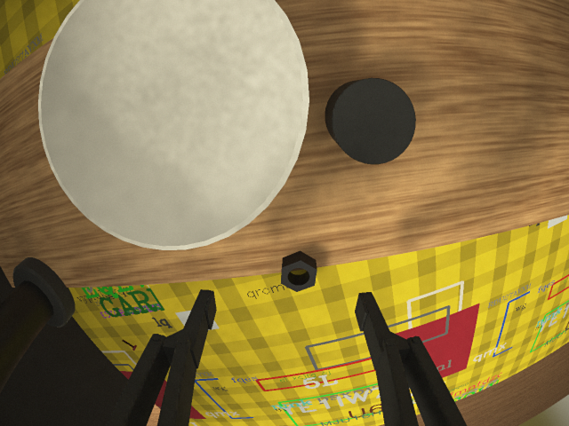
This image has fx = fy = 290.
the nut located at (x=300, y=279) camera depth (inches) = 8.6
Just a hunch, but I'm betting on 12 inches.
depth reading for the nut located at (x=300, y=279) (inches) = 8.6
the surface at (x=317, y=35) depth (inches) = 6
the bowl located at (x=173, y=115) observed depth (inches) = 6.7
